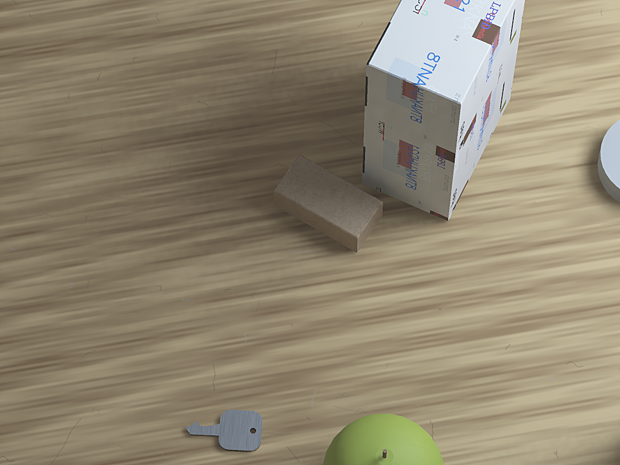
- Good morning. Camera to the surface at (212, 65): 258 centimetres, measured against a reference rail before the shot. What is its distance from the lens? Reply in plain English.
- The distance between the lens and the surface at (212, 65) is 258 centimetres.
